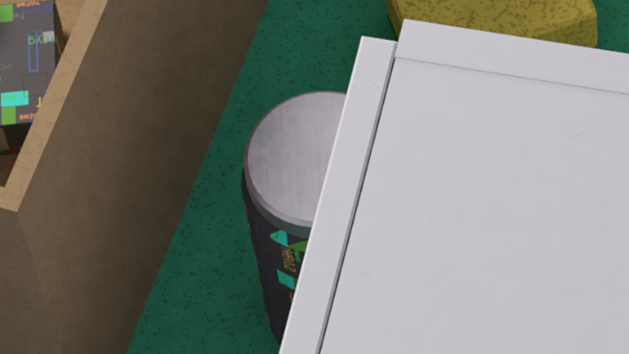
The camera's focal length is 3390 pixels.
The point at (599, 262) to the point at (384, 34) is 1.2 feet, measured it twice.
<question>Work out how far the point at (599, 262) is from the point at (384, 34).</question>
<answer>The stated value is 1.2 feet.</answer>
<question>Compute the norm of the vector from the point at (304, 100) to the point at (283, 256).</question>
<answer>I get 0.2 feet.</answer>
